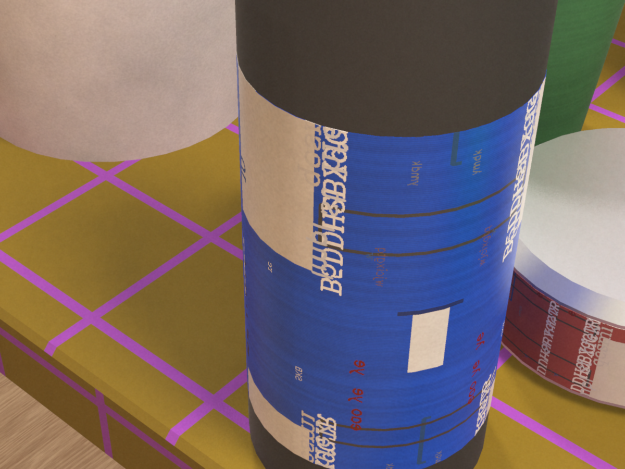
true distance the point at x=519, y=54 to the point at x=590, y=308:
9.6 cm
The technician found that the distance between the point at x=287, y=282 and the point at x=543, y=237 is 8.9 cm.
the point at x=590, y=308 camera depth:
27.1 cm
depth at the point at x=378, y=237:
20.9 cm
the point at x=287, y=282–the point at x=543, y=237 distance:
8.9 cm
